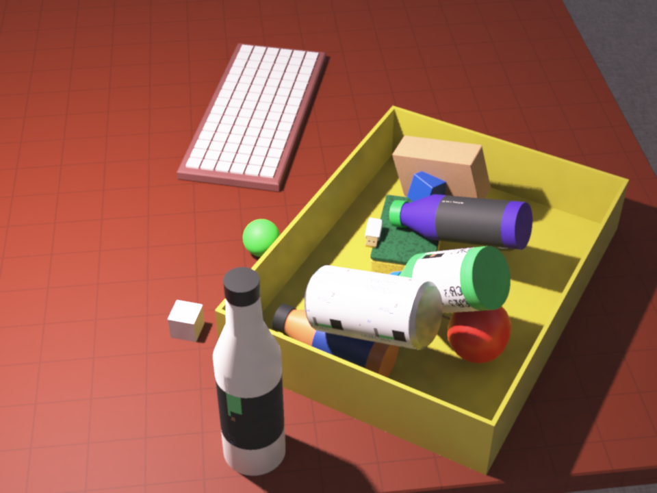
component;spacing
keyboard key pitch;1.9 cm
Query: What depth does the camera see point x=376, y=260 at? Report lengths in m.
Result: approx. 1.199 meters
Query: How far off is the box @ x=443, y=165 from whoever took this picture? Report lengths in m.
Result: approx. 1.219 meters
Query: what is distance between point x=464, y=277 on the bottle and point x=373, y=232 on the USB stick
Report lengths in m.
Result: approx. 0.195 meters
